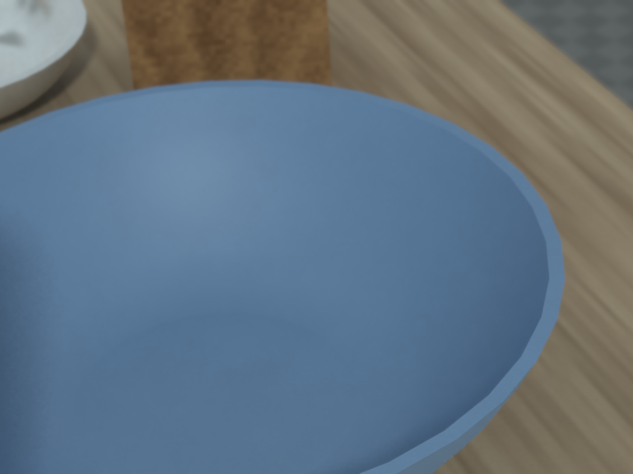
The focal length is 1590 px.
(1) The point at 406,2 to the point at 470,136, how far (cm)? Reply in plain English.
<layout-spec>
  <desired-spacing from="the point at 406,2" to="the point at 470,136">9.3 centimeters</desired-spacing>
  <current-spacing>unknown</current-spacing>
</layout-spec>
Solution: 15.2 cm or so.
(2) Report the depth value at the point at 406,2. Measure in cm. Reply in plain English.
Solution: About 49.6 cm.
